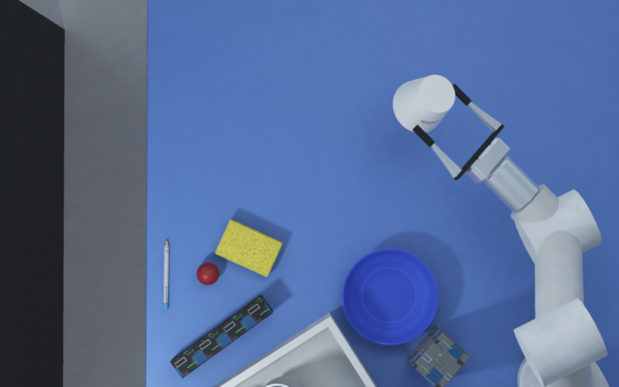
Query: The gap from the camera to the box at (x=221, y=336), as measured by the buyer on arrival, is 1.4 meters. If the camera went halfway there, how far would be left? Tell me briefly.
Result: Going by the figure you gave, it's 0.7 meters.
